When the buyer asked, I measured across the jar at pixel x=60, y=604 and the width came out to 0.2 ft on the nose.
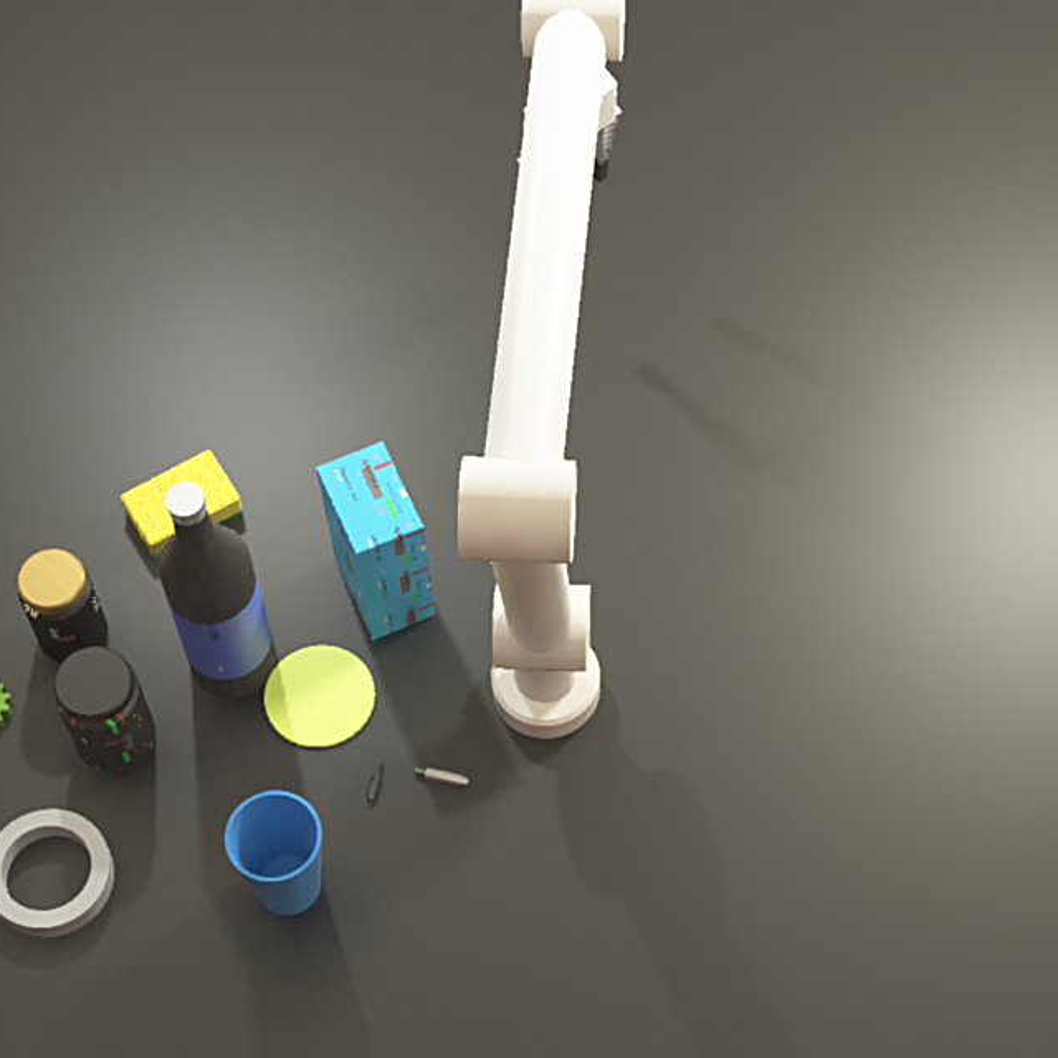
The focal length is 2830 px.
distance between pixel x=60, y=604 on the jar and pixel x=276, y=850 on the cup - 0.9 ft
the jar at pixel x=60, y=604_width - 0.2 ft
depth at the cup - 7.9 ft
